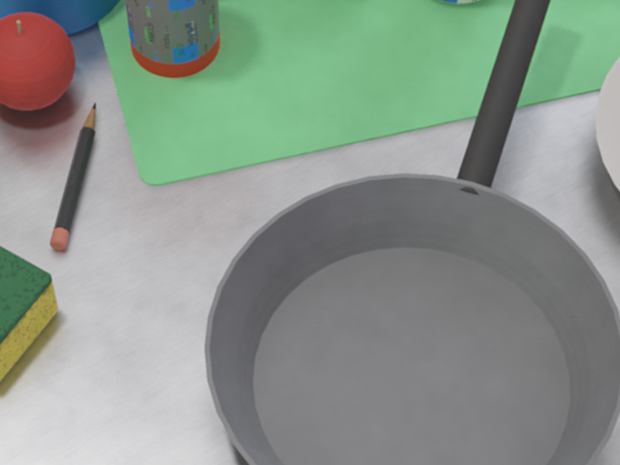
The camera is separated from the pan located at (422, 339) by 104.7 cm.
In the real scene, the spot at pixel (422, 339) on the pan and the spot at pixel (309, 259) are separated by 8.5 cm, point to point.
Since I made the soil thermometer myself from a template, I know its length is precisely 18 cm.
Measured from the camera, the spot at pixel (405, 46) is 117.5 cm away.
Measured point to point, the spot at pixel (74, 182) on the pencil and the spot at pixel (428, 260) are 22.8 cm apart.
